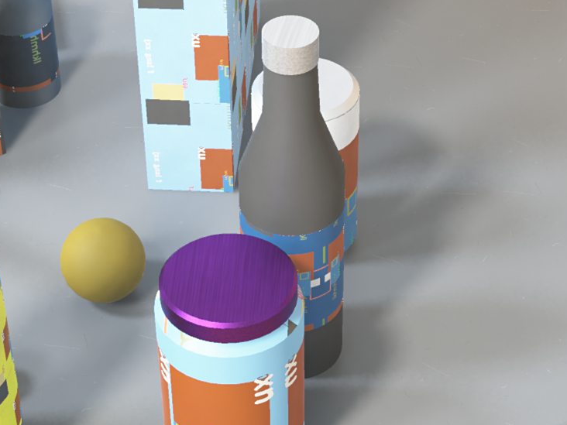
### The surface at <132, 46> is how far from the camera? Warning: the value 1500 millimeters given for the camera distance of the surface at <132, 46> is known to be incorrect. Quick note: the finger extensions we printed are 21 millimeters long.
~1286 millimeters

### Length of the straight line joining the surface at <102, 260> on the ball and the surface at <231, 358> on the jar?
~179 millimeters

